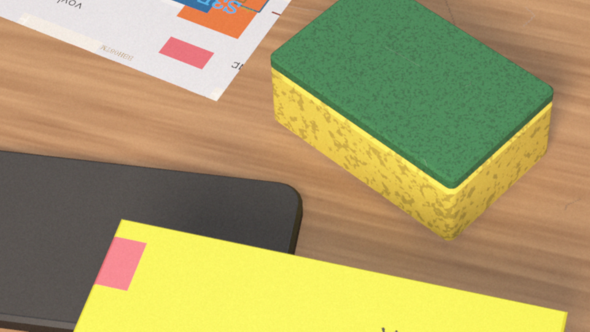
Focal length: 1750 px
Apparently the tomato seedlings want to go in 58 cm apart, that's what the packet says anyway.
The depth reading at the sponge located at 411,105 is 60.8 cm.
